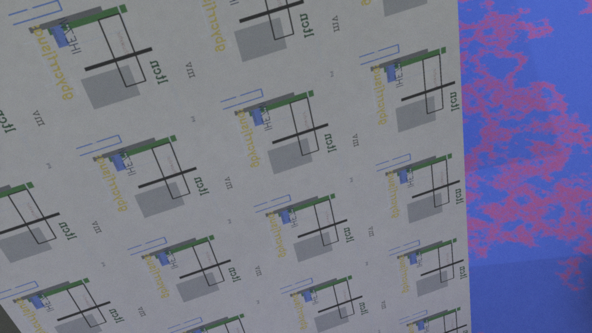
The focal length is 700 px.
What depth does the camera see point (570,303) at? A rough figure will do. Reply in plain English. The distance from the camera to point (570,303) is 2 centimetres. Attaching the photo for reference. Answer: That 2 centimetres doesn't fit this picture. I'd estimate 39 centimetres.
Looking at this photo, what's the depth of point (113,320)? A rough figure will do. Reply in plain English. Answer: Depth: 30 centimetres.
